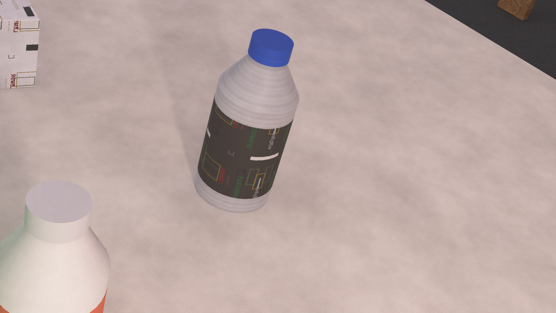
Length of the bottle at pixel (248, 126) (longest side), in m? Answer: 0.143
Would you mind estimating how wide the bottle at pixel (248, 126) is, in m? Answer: 0.059
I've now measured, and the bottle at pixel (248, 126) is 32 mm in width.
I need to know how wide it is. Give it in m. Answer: 0.032
